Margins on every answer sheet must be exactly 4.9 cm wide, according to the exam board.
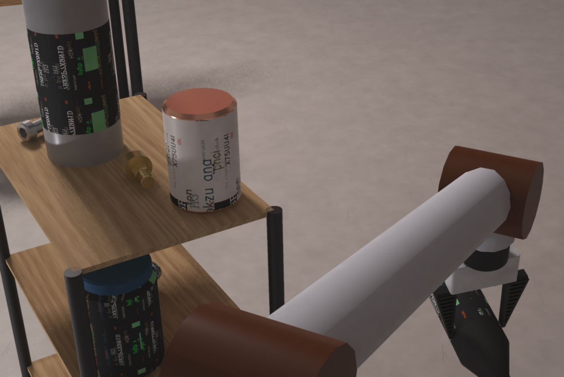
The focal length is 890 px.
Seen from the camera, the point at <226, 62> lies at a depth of 282.4 cm.
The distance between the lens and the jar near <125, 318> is 90.5 cm.
